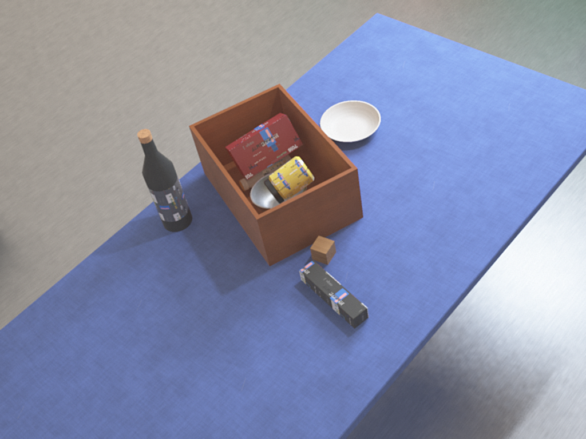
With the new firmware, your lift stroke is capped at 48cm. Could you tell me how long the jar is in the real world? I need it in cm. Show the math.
Distance from the camera ~ 180.9 cm
Edges: (271, 193), (306, 167)
Span in the image = sqrt((306 - 271)**2 + (193 - 167)**2) = 44 px
Focal length ~ 780 px
Real span = distance from the camera * span in the image / focal length = 180.9 * 44 / 780 = 10.2 cm
